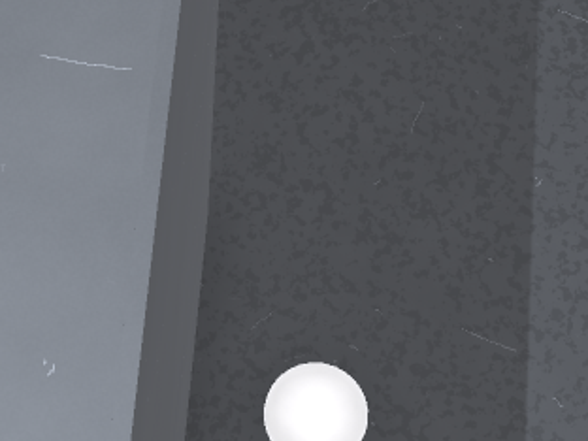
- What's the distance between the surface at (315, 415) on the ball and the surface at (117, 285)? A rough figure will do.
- 57 centimeters
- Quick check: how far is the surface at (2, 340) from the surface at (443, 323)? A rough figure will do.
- 68 centimeters
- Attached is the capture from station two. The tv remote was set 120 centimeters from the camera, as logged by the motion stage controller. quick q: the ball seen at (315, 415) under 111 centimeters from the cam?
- yes
